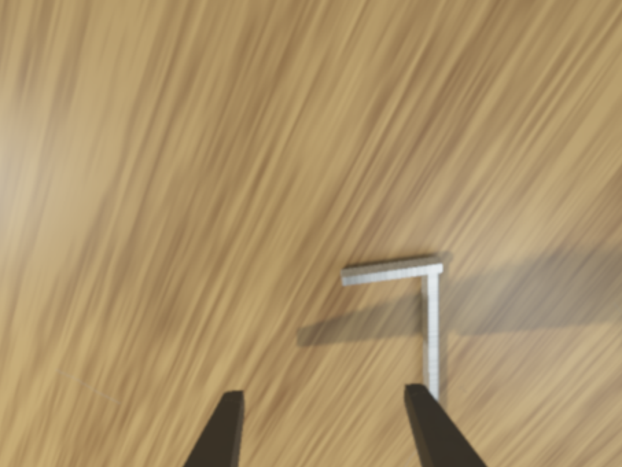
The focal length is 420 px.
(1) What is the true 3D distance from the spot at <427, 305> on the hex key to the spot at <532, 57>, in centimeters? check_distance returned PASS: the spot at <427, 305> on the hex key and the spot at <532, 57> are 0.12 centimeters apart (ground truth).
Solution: It looks closer to 7.9 centimeters, so I'd double-check that 0.12 centimeters.
